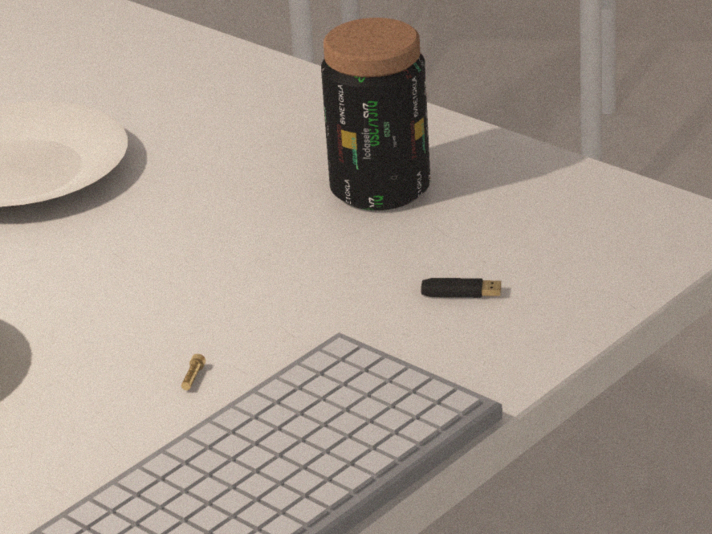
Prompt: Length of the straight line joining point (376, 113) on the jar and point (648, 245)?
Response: 0.7ft

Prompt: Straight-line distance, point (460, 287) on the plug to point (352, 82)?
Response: 0.5ft

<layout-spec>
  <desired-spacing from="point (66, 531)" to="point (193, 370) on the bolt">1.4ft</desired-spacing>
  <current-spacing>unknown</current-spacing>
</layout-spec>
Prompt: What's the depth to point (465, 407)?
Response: 4.4ft

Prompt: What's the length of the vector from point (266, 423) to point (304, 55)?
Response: 5.7ft

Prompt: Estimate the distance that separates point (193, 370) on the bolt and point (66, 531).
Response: 0.6ft

